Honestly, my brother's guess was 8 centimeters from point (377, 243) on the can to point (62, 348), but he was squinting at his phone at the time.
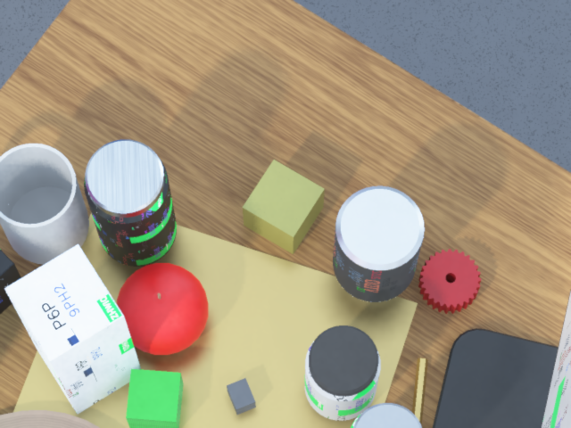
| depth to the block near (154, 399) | 159 centimeters |
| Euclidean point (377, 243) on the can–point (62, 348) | 29 centimeters |
